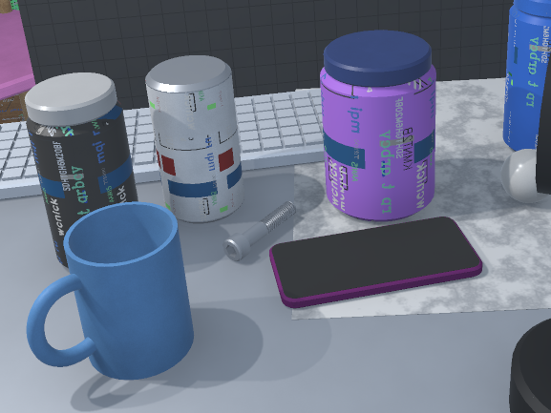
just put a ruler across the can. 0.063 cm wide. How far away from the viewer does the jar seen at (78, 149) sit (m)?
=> 0.556 m
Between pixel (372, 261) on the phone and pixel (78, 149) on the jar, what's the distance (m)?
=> 0.219 m
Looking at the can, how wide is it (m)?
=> That 0.063 cm doesn't fit this picture. I'd estimate 0.063 m.
